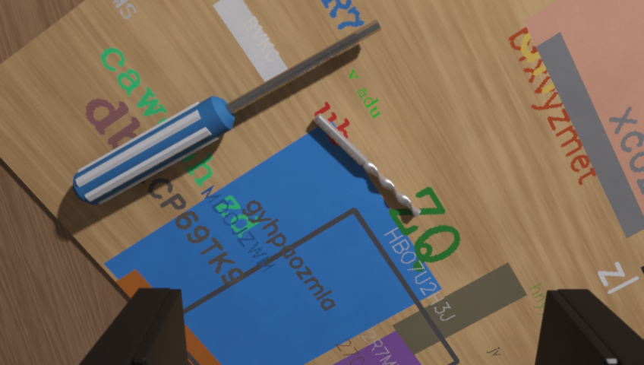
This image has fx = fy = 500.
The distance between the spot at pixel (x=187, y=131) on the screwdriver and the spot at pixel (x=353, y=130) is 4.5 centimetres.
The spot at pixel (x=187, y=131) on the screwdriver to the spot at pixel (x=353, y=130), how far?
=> 4.5 centimetres
